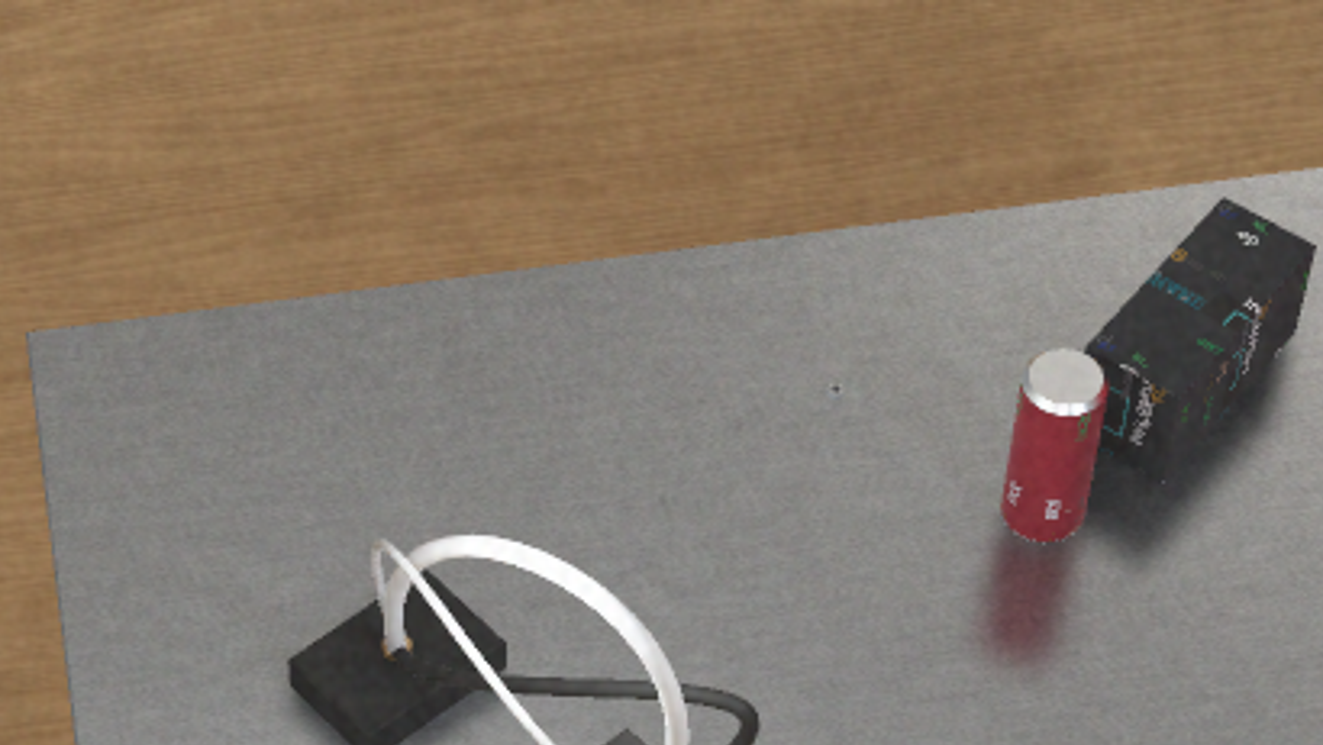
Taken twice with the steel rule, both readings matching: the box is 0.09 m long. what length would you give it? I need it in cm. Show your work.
True size ≈ 9.0 cm (from the question)
So the length is 9.0 cm.
